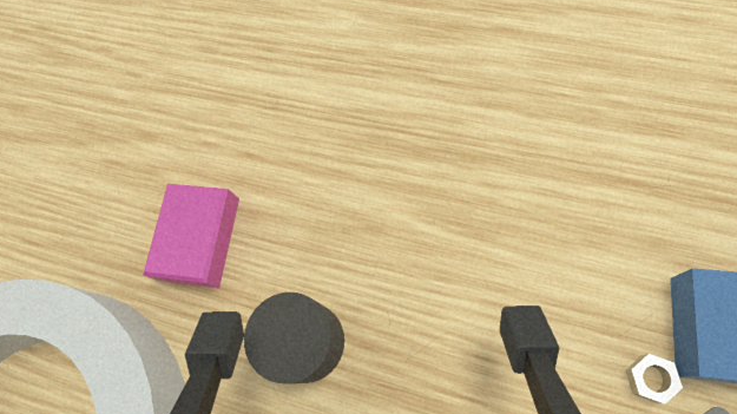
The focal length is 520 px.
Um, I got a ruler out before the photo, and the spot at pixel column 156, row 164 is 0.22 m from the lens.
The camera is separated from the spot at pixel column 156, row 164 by 0.22 m.
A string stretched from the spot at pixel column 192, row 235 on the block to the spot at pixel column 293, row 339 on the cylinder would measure 0.06 m.
